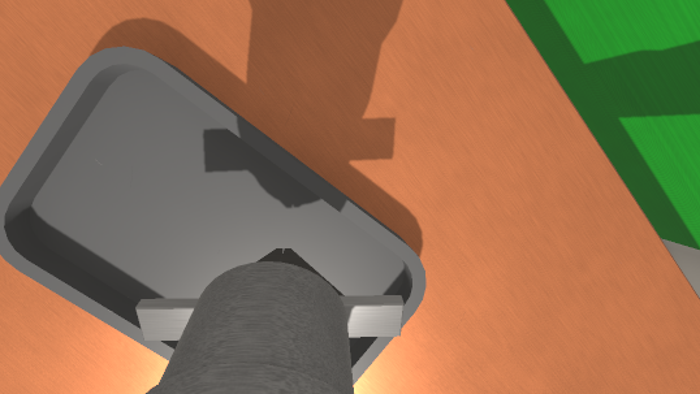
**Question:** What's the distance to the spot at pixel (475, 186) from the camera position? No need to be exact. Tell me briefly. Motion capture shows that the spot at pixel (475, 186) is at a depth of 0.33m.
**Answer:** The camera is 0.33m from the spot at pixel (475, 186).

